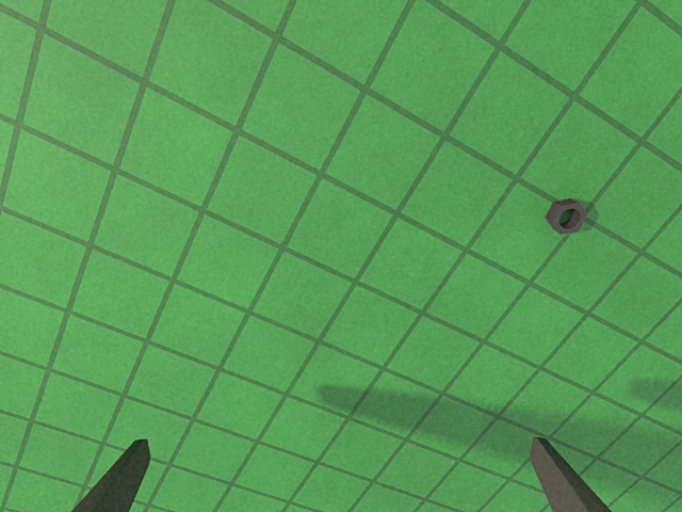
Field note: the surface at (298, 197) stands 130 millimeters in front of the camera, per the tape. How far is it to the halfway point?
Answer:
65 millimeters
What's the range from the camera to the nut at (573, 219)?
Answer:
134 millimeters
